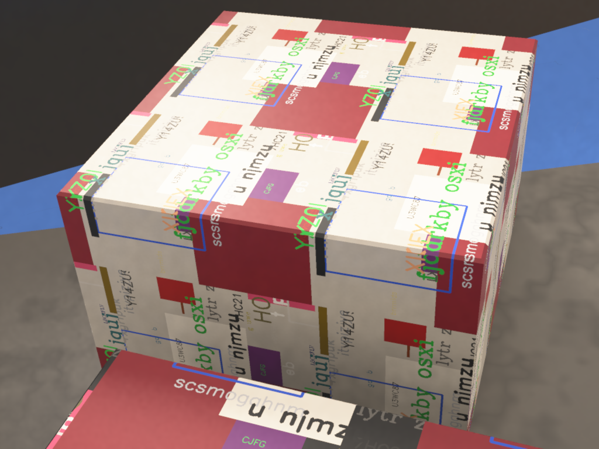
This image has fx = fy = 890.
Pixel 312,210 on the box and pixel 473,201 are 3.9 centimetres apart.
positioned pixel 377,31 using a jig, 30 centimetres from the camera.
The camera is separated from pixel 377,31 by 30 centimetres.
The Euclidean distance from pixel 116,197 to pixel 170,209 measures 1.6 centimetres.
